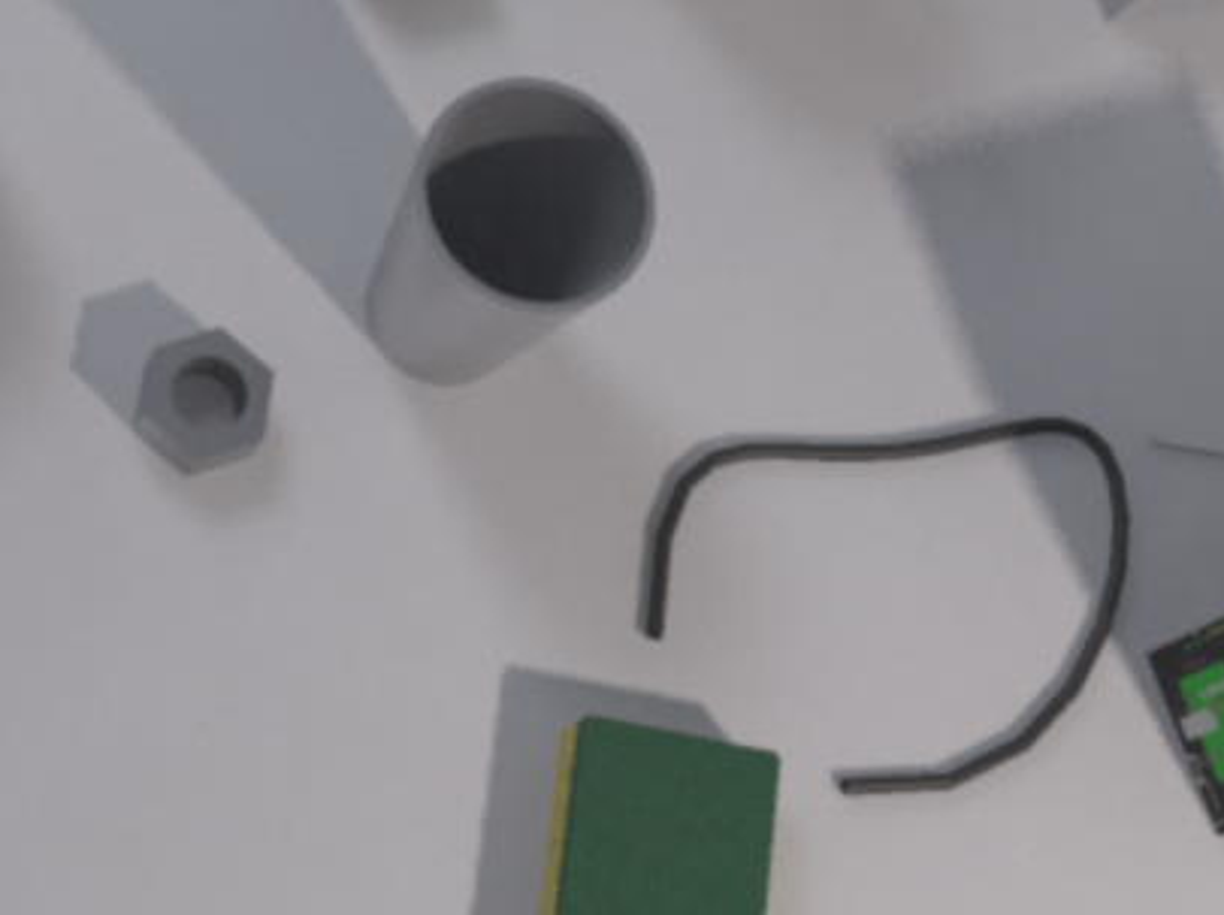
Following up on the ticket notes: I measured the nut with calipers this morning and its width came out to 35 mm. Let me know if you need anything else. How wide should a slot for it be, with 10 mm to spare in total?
45 mm.
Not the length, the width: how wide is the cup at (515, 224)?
~58 mm.
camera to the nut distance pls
~855 mm.
